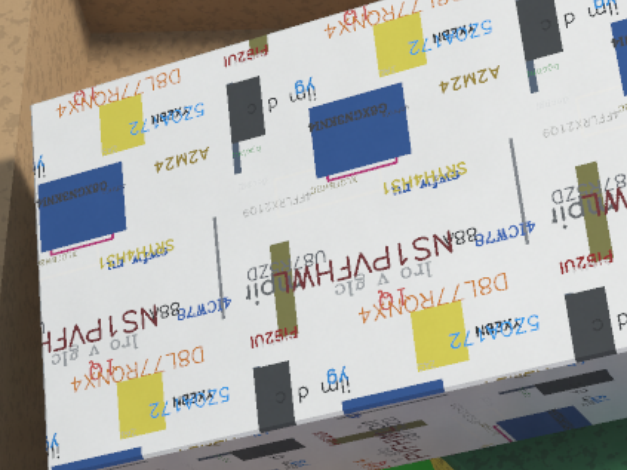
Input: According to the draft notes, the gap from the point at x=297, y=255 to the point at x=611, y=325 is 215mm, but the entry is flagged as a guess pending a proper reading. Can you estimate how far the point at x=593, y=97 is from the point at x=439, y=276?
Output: 54mm
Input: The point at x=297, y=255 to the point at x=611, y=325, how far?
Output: 78mm
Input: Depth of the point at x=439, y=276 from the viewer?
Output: 416mm
